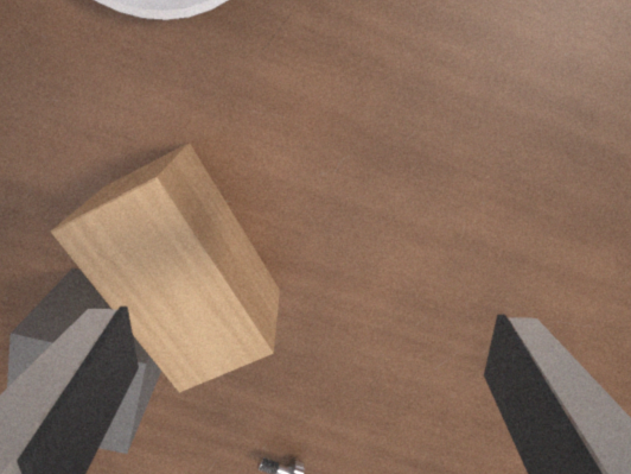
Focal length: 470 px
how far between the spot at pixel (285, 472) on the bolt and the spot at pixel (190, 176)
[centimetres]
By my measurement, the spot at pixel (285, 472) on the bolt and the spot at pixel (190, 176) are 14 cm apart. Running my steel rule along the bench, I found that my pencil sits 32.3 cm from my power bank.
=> 14
